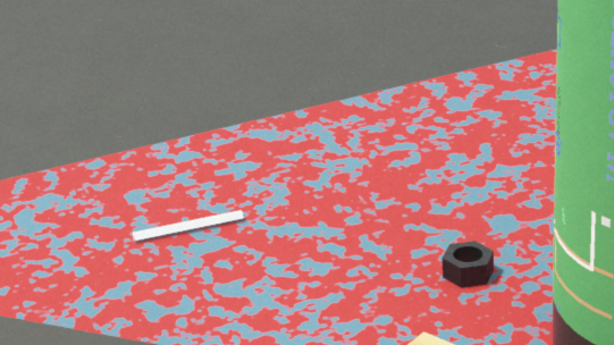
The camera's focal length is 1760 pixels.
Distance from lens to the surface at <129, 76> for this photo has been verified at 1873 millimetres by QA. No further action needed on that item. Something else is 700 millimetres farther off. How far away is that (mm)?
2573 millimetres
